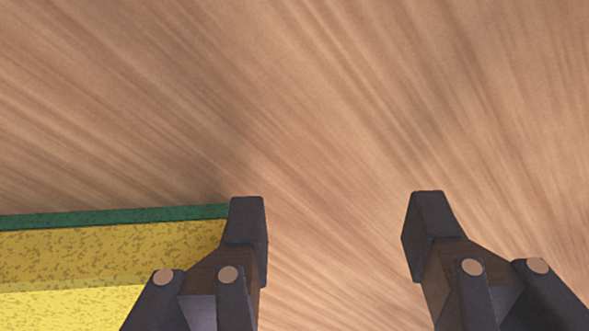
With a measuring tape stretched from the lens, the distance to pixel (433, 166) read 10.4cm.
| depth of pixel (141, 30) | 7.2cm. |
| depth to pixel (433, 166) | 10.4cm. |
